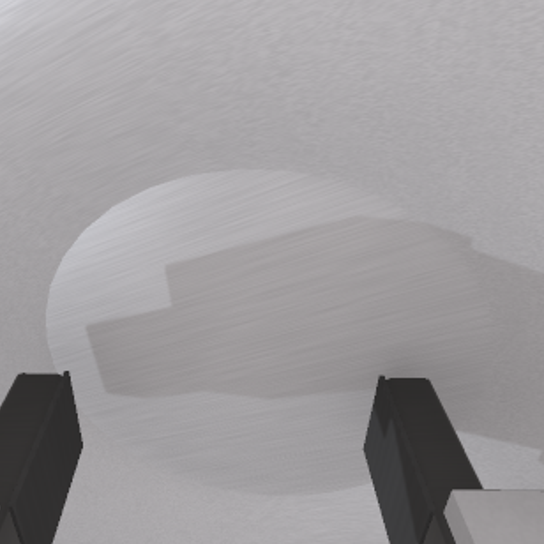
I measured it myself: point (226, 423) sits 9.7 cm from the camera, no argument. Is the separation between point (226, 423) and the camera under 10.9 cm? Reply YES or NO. YES.
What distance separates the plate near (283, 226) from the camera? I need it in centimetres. 7.2 cm.
